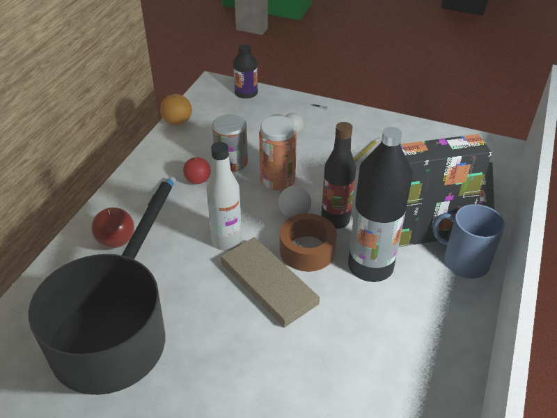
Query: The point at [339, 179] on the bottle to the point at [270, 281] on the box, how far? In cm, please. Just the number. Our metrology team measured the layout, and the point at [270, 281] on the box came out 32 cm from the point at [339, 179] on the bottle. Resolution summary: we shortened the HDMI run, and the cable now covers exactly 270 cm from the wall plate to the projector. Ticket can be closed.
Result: 32
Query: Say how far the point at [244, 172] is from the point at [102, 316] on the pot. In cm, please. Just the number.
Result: 63.9
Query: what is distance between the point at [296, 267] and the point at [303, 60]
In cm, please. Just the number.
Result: 281.6
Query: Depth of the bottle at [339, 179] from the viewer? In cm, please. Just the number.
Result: 162.2
